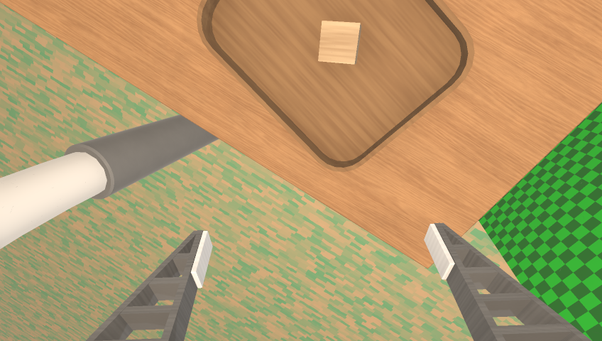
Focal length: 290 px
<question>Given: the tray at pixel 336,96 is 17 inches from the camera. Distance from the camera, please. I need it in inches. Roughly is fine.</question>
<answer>17 inches.</answer>
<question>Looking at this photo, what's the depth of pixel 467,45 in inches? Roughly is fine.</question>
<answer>About 14 inches.</answer>
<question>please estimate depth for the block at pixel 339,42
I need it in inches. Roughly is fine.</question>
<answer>About 14 inches.</answer>
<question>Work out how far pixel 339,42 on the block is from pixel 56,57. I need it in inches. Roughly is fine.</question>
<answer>About 92 inches.</answer>
